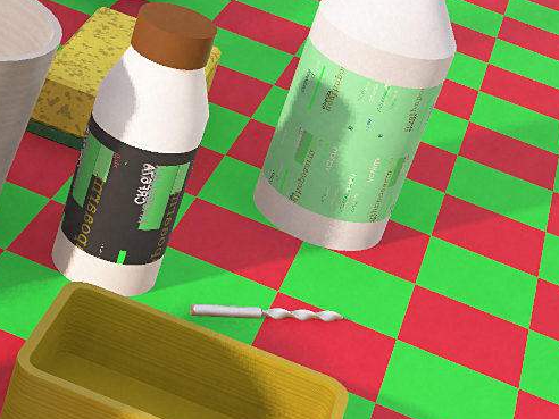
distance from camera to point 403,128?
0.668m
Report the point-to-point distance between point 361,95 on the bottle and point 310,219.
0.063m
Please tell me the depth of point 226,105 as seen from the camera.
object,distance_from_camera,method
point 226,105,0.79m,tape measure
0.79m
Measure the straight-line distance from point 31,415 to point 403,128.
0.242m
